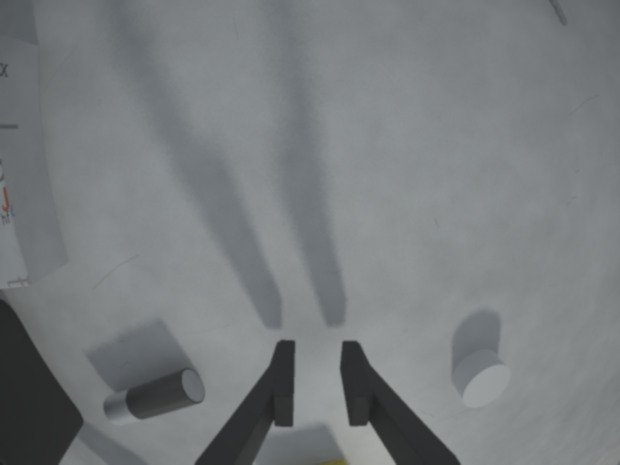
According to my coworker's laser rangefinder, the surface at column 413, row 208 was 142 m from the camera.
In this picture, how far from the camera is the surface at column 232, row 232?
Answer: About 140 millimeters
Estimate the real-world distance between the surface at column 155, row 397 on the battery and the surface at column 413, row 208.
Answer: About 165 millimeters
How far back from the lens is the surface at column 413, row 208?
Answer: That 142 m doesn't fit this picture. I'd estimate 142 millimeters.
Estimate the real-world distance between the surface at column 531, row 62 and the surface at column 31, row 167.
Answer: About 266 millimeters
